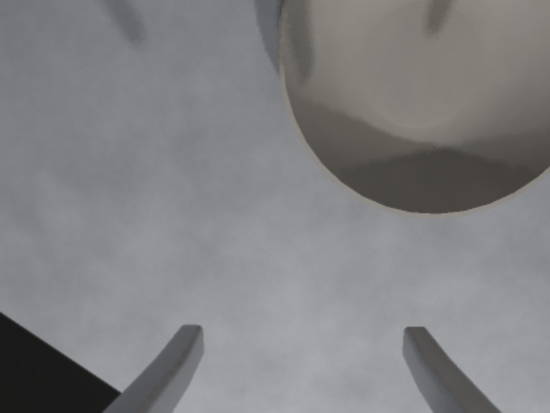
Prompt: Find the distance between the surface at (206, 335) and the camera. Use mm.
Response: about 271 mm

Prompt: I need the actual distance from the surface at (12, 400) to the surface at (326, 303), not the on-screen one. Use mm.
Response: about 1587 mm

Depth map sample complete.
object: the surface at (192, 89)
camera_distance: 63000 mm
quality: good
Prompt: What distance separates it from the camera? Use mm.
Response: About 229 mm, going by the photo. Is 63000 mm a typo?

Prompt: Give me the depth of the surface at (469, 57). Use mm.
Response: about 207 mm

